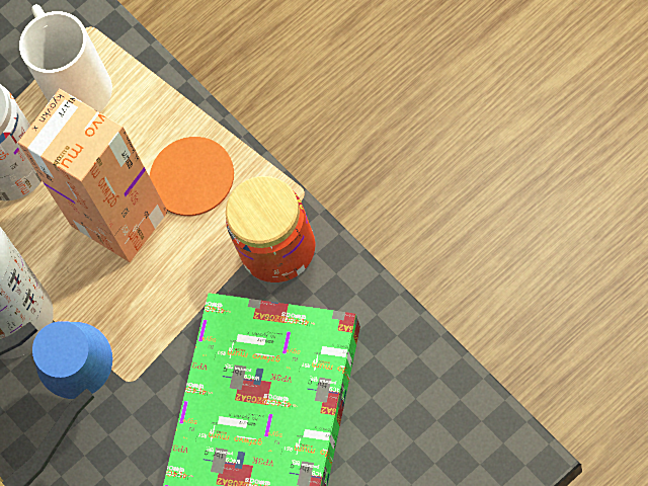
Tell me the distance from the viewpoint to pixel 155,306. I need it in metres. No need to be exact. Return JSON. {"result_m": 2.1}
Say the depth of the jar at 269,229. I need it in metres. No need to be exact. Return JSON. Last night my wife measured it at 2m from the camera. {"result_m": 2}
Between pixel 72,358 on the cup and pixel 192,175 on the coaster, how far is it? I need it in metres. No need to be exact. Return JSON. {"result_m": 0.3}
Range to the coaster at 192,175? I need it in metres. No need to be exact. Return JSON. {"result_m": 2.1}
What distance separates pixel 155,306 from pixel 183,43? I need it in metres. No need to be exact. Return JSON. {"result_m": 1.2}
